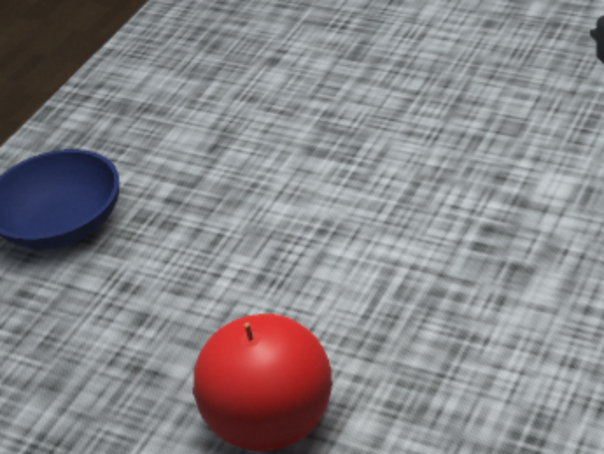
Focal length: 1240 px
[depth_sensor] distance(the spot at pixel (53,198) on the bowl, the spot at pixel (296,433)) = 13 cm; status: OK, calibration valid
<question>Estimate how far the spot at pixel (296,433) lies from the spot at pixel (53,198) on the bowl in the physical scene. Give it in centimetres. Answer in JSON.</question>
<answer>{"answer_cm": 13}</answer>
